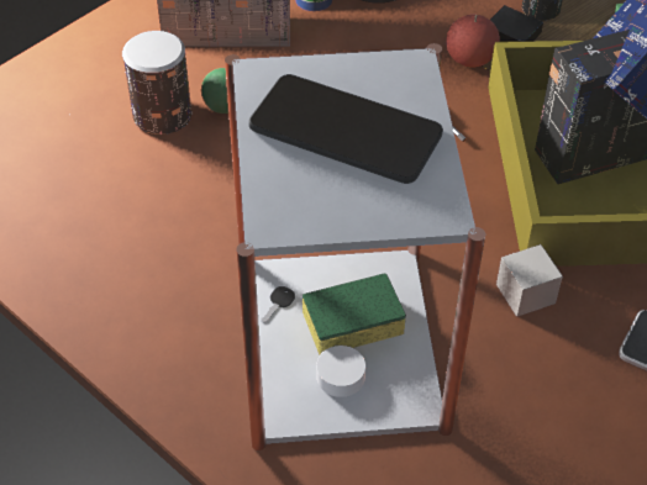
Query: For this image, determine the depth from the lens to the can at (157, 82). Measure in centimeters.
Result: Looks like 142.1 cm.
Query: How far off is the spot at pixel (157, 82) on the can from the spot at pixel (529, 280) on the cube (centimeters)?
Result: Around 49.6 cm, point to point.
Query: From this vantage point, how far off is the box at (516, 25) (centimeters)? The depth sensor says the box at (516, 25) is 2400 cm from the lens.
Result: That 2400 cm doesn't fit this picture. I'd estimate 159.9 cm.
